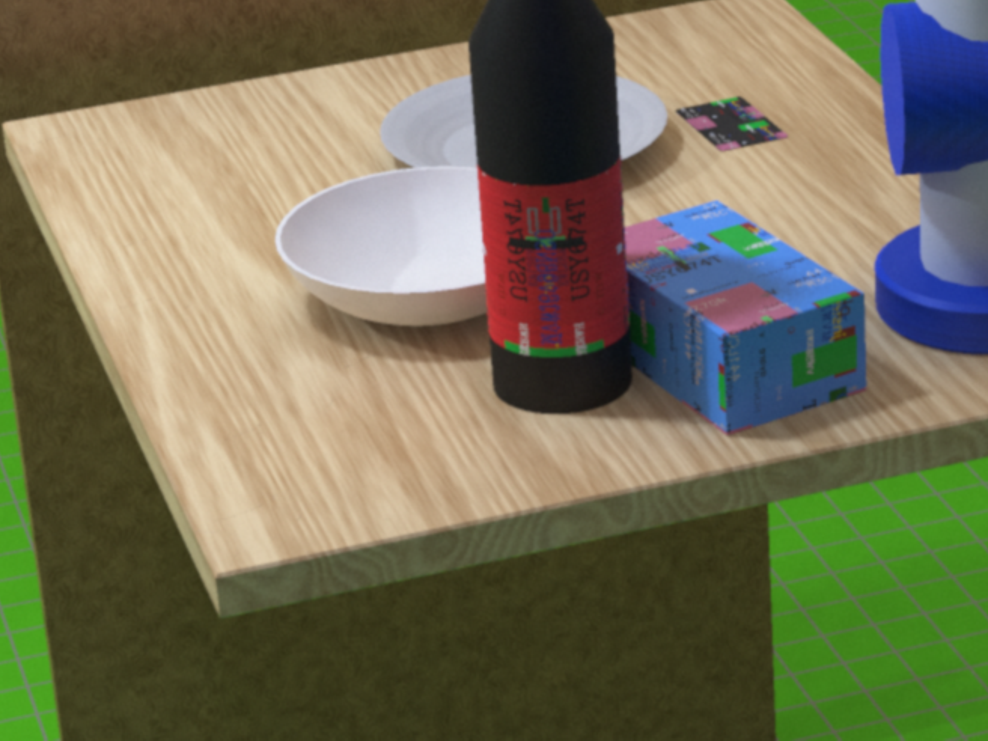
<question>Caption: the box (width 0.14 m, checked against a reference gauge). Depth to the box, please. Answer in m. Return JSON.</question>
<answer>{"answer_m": 1.93}</answer>
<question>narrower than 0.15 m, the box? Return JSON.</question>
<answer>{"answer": true}</answer>
